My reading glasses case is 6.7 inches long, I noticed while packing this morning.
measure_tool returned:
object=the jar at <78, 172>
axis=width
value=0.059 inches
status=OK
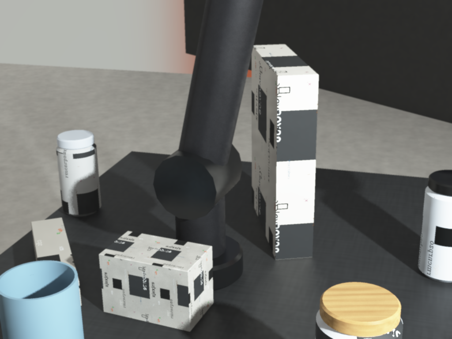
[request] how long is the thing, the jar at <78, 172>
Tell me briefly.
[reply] Approximately 5.3 inches.
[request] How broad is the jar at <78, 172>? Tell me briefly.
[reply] 0.059 inches can't be right. It looks like about 2.4 inches.
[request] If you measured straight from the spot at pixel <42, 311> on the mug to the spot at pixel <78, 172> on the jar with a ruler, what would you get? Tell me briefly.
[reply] I get 15.8 inches.
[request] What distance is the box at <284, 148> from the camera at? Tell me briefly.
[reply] It's about 36.2 inches away.
